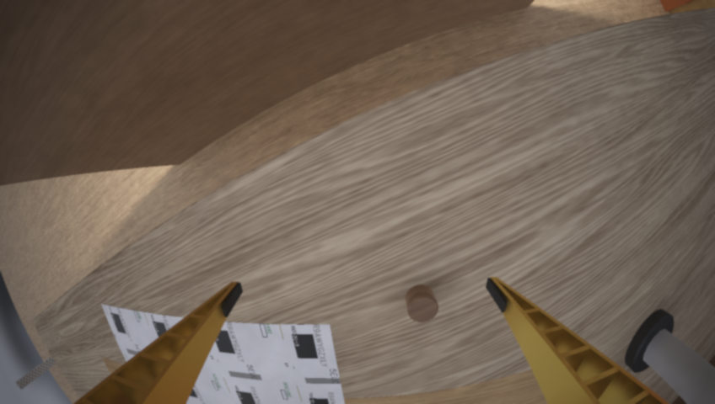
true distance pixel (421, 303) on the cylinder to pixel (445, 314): 1.6 inches
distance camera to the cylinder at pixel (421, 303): 7.4 inches
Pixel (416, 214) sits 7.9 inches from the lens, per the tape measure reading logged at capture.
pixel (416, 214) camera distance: 7.9 inches
